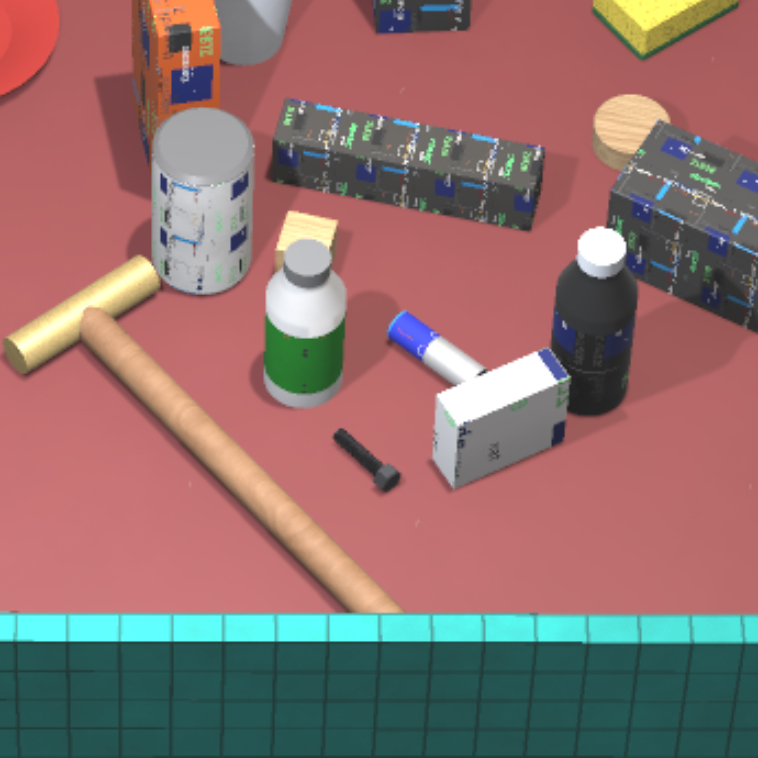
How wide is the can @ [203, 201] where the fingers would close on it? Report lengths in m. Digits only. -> 0.06
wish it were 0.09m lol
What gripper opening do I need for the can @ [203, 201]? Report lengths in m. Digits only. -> 0.06
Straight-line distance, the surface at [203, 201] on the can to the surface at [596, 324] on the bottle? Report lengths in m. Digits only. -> 0.27
